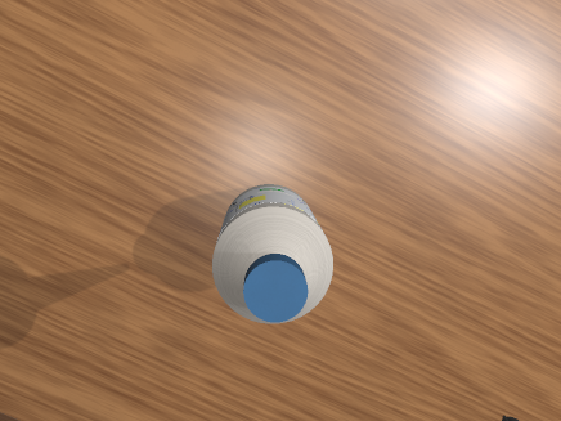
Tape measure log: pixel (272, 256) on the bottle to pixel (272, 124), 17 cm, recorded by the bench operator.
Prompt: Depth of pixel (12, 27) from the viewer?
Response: ~41 cm

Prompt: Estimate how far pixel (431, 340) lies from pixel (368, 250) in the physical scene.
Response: ~10 cm

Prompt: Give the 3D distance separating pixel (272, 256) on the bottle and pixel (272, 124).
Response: 17 cm

